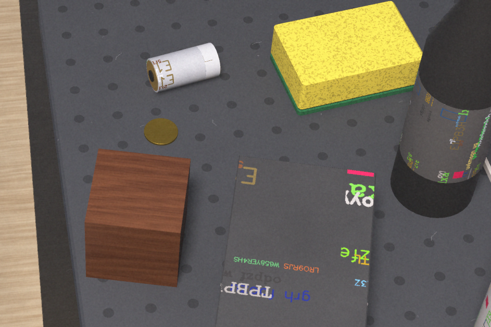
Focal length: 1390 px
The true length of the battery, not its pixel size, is 0.054 metres.
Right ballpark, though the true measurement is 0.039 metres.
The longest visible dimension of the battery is 0.039 metres.
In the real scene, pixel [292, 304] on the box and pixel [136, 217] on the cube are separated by 0.086 metres, point to point.
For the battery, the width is 0.019 metres.
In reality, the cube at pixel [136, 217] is 0.046 metres wide.
